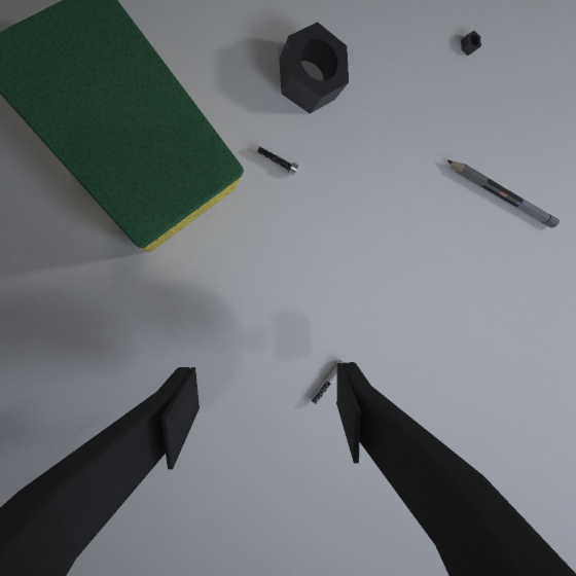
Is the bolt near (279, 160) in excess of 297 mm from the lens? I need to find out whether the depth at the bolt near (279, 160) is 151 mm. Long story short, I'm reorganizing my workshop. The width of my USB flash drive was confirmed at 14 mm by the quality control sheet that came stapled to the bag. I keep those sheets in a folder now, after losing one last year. No.
